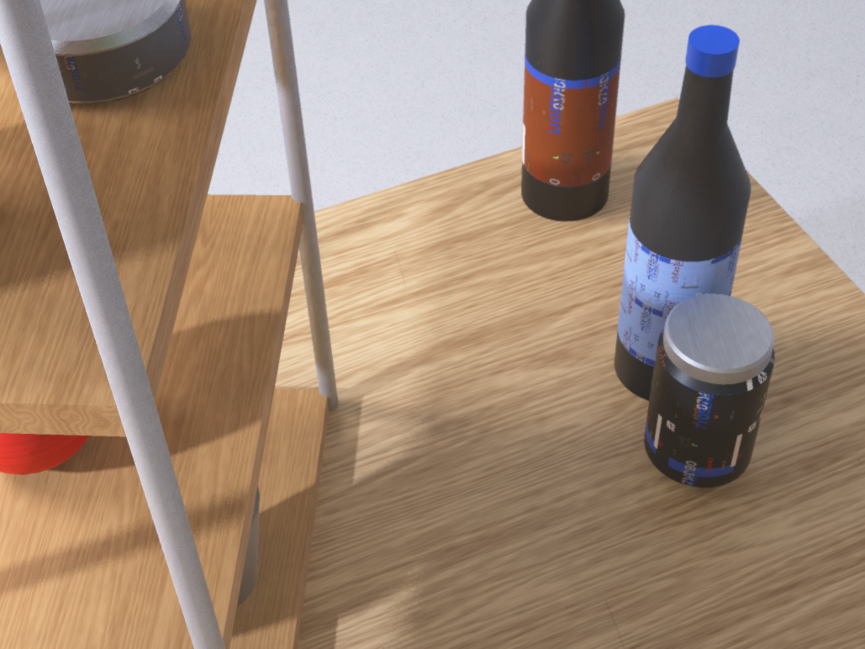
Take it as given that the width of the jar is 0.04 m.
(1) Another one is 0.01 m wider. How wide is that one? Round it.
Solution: 0.05 m
